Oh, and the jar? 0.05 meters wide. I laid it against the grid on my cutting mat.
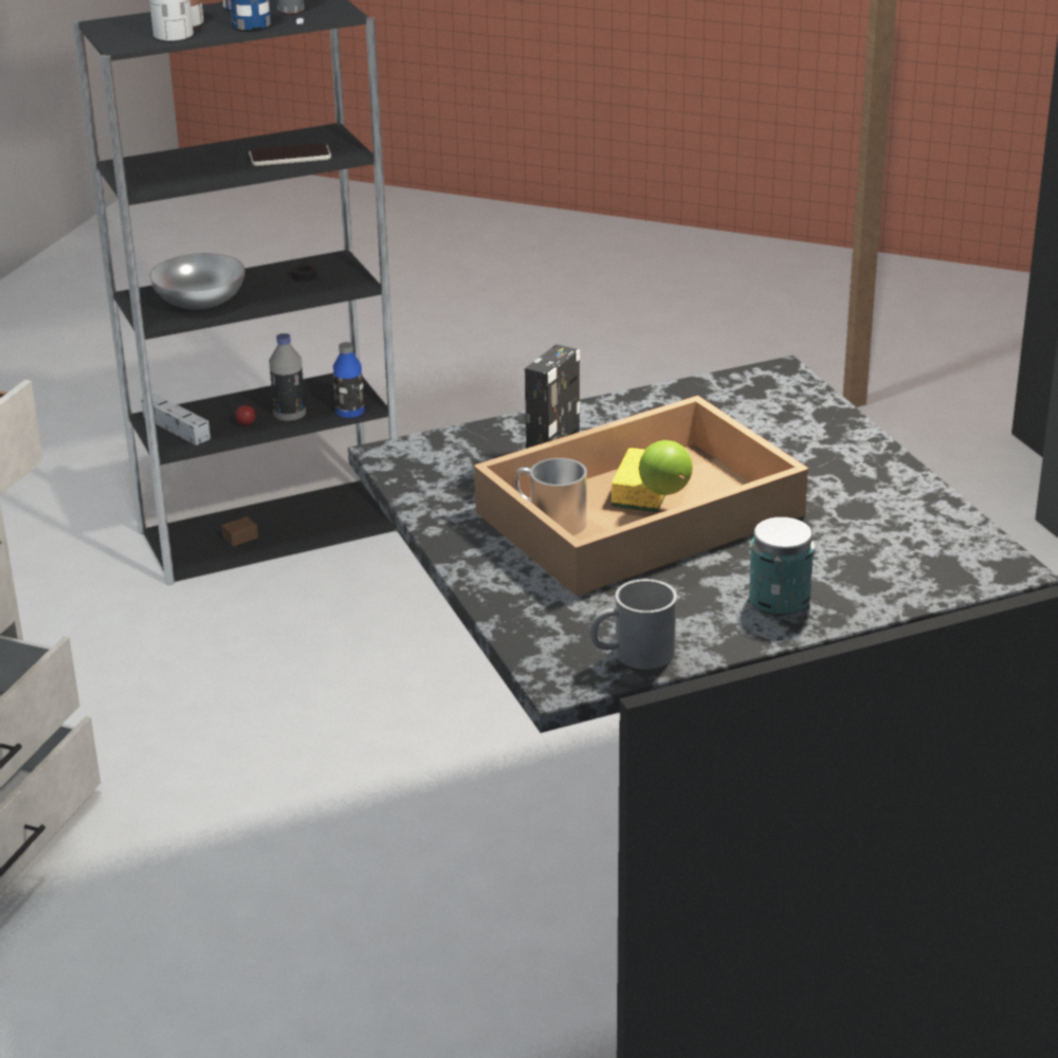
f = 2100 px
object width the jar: 0.05 meters
